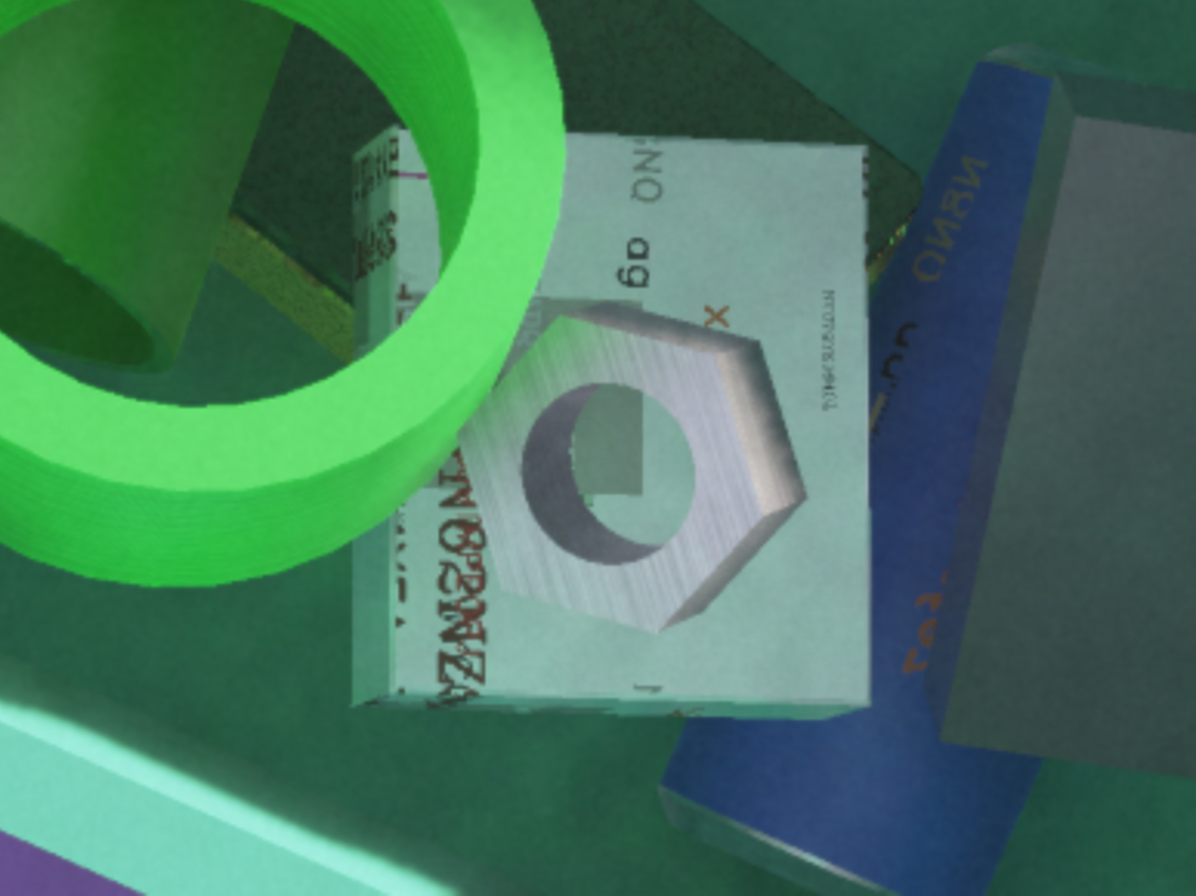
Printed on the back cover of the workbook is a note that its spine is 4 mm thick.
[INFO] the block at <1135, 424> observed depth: 954 mm.
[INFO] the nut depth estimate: 879 mm.
